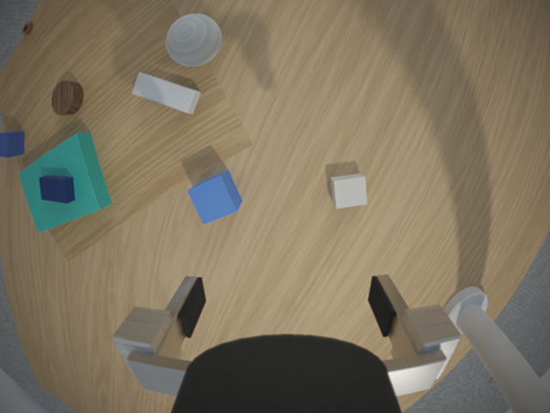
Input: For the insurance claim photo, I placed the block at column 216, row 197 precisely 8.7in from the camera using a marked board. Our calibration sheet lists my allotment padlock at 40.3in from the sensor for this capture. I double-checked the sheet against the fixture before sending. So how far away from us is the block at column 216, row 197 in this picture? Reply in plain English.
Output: The distance between the lens and the block at column 216, row 197 is 8.7in.
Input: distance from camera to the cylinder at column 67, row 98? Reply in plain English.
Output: The cylinder at column 67, row 98 has a depth from the camera of 8.2in.
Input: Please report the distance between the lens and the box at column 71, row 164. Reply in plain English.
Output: The box at column 71, row 164 is at a depth of 8.8in.
